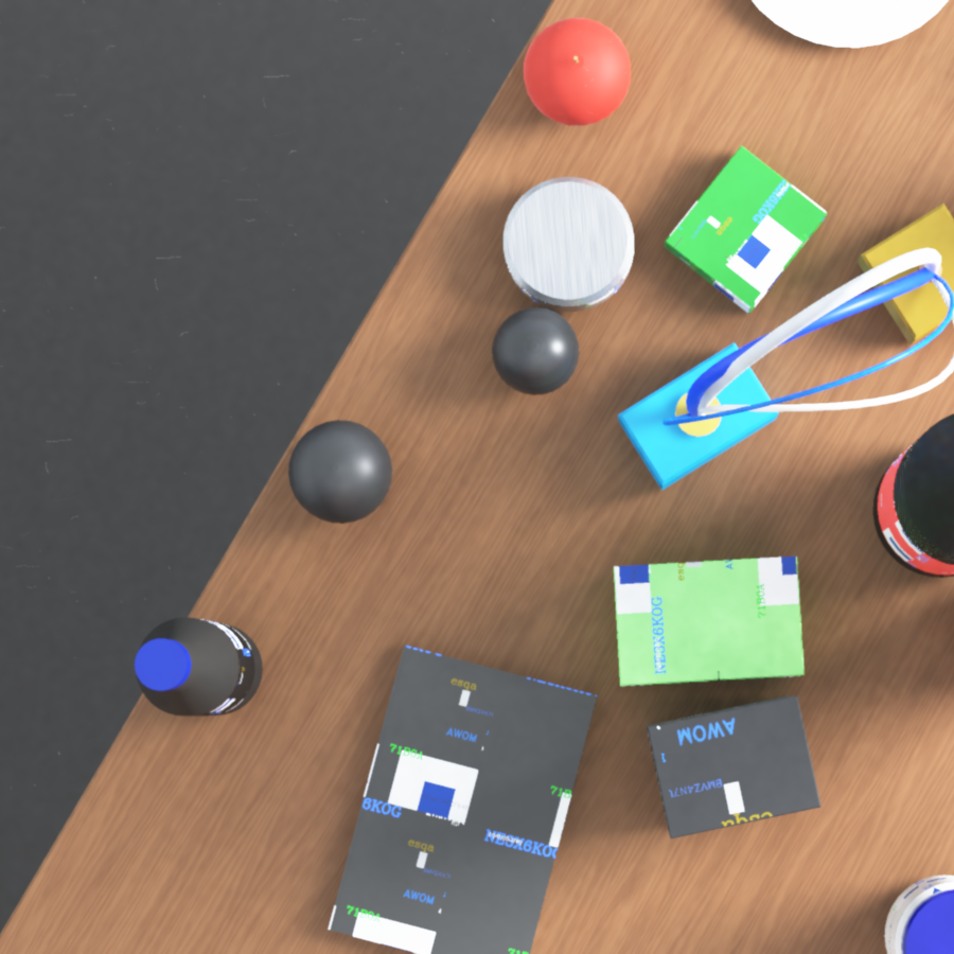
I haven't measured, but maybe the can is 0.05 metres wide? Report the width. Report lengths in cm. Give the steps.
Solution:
Depth ≈ 194.0 cm
Edge pixels: (504, 244), (633, 244)
Apparent size = 633 − 504 = 129 px
Focal length ≈ 2990 px
Real size = depth × apparent size ÷ focal length = 194.0 × 129 ÷ 2990 = 8.4 cm
